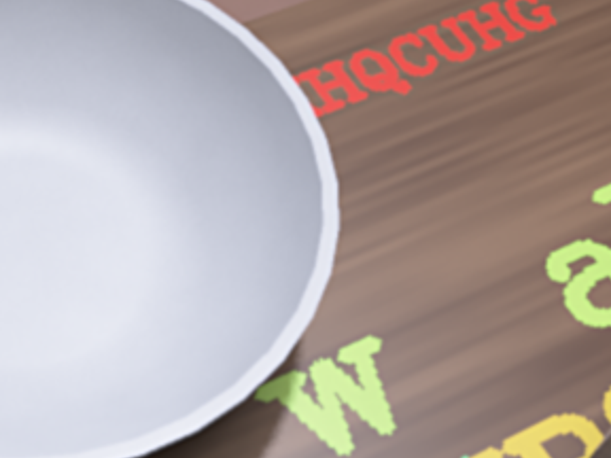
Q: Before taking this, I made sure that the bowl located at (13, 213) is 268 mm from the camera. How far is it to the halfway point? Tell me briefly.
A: It works out to 134 mm.
